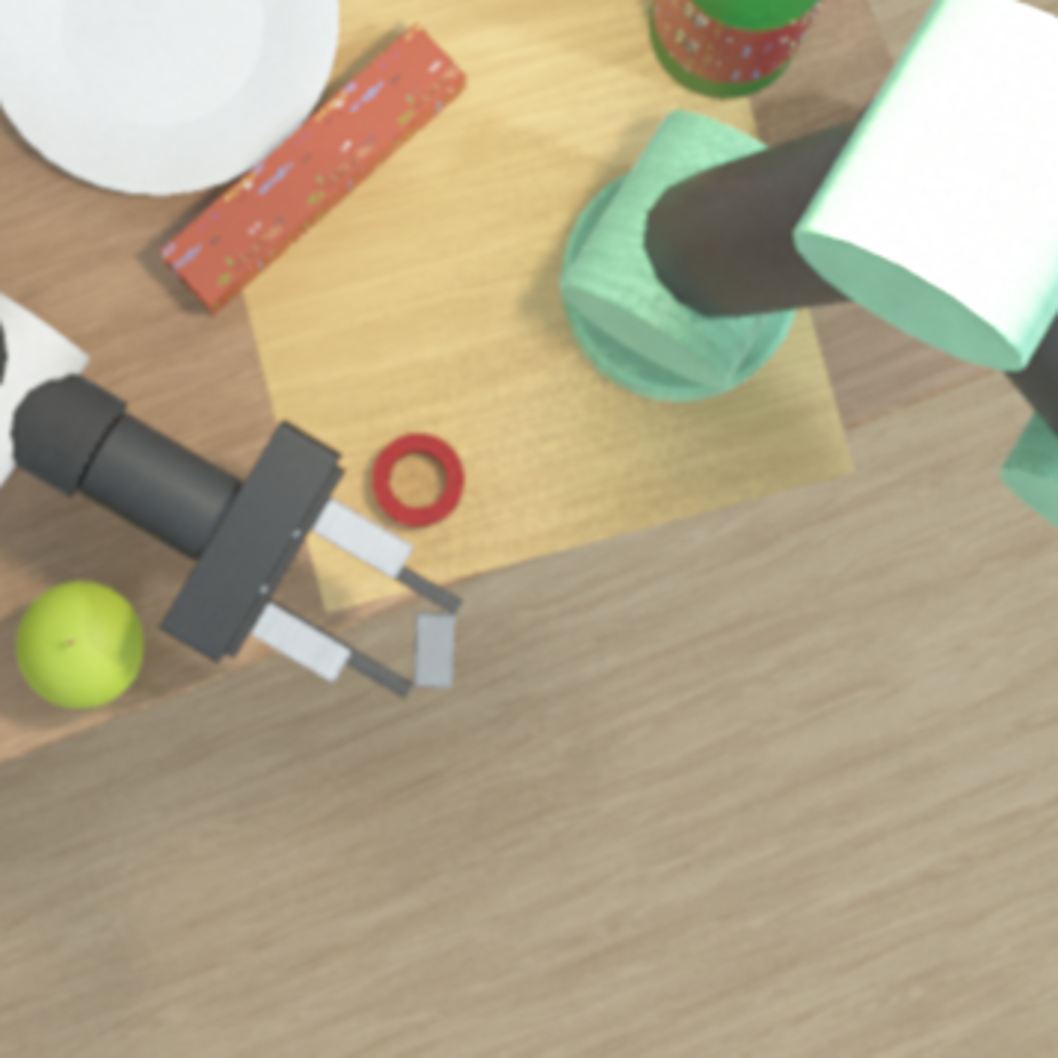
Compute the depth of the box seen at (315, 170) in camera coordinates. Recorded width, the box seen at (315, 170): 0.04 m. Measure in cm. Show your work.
Physical size ≈ 4.0 cm (your figure)
Edge pixels: (287, 137), (342, 199)
Apparent size = √((342 − 287)² + (199 − 137)²) = 83 px
Focal length ≈ 2810 px
Distance from the camera = focal length × physical size / apparent size = 2810 × 4.0 / 83 = 135.4 cm
